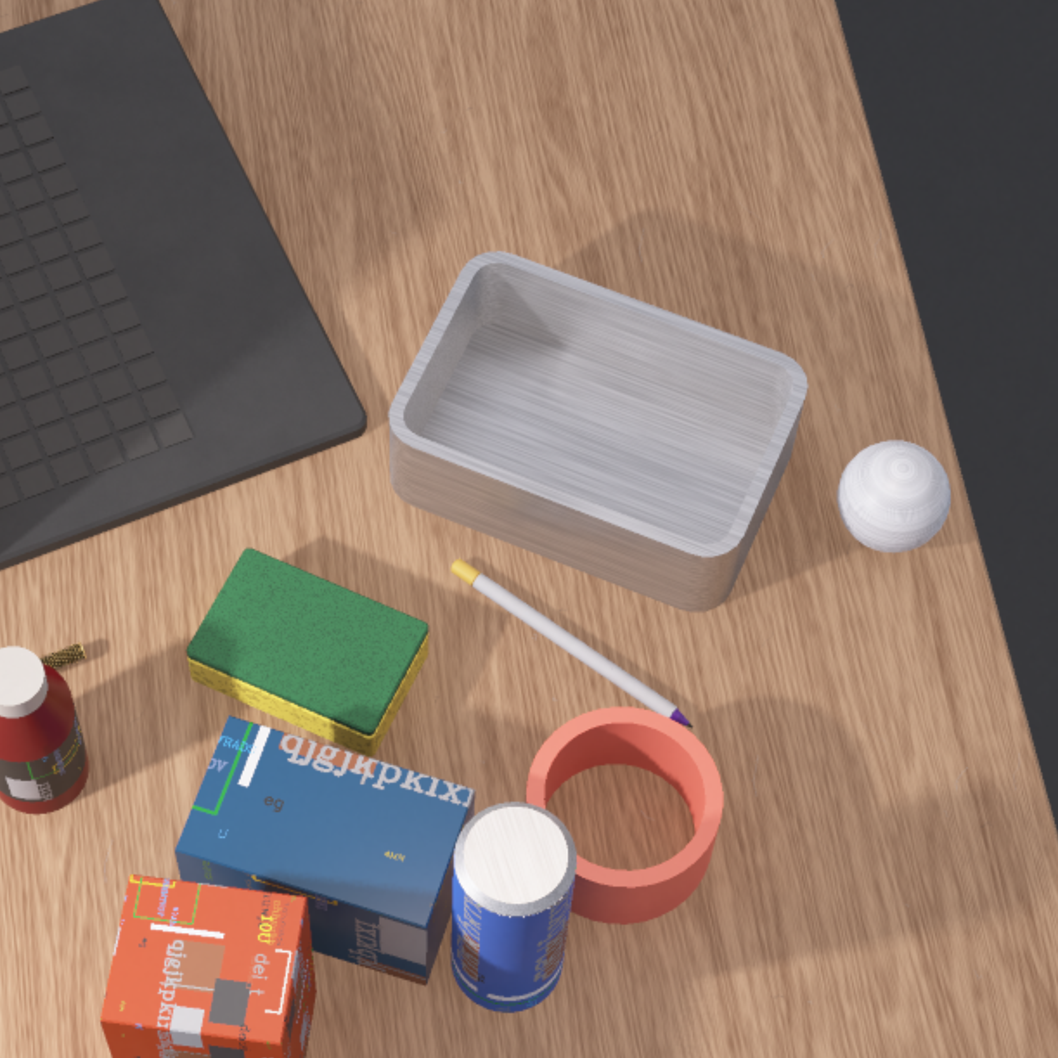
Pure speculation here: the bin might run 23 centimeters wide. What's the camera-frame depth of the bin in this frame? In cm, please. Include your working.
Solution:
Physical span ~ 19.2 cm
Opposite edges: (416, 359), (771, 496)
Span in pixels = sqrt((771 - 416)**2 + (496 - 359)**2) = 381 px
Focal length ~ 2660 px
Depth = focal length * physical span / span in pixels = 2660 * 19.2 / 381 = 134.0 cm
